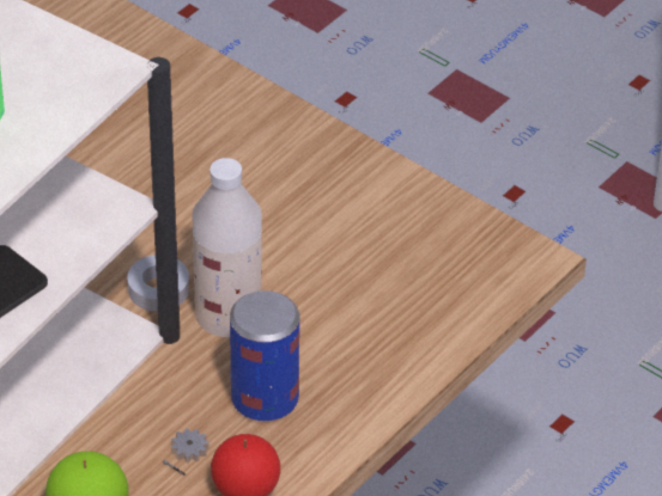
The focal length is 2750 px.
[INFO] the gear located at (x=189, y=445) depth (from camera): 9 ft
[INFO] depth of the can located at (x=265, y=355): 8 ft
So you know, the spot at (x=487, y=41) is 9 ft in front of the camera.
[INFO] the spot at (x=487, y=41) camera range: 9 ft
